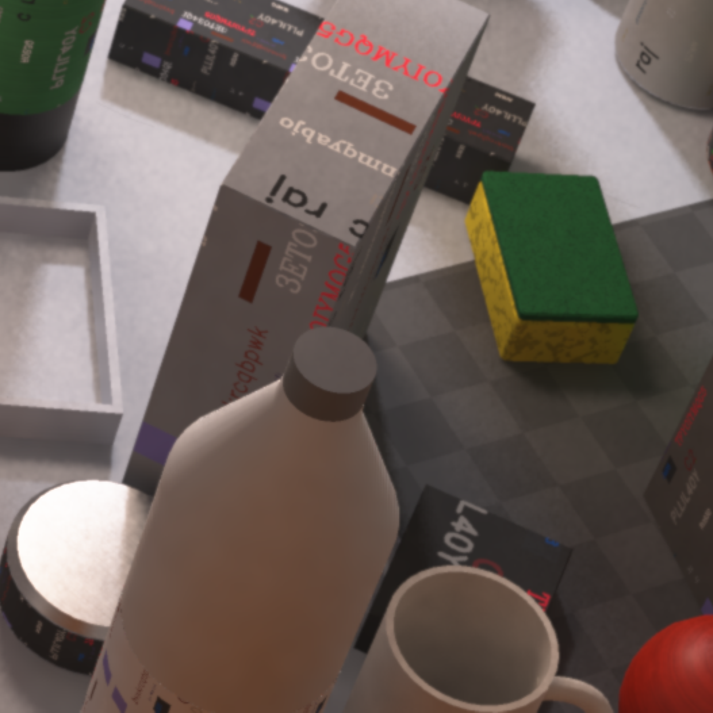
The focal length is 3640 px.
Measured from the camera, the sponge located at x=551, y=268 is 1.71 meters away.
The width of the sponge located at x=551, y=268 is 0.07 meters.
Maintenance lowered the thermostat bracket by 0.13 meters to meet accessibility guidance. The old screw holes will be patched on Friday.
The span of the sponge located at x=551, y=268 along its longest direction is 0.1 meters.
